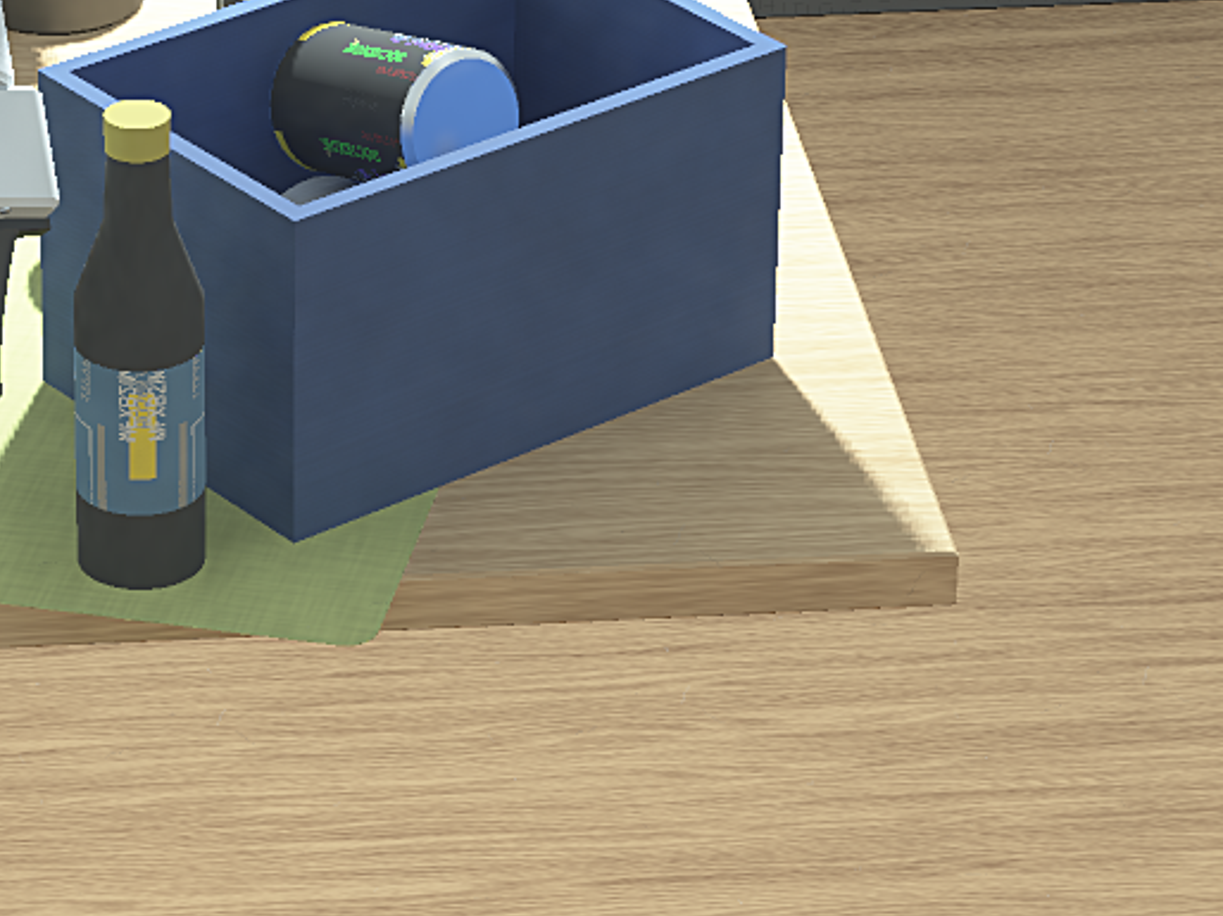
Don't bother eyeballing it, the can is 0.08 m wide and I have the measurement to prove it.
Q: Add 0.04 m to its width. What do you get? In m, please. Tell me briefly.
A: That comes to 0.12 m.
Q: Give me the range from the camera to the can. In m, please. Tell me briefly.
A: The distance from the camera to the can is 3.5 m.
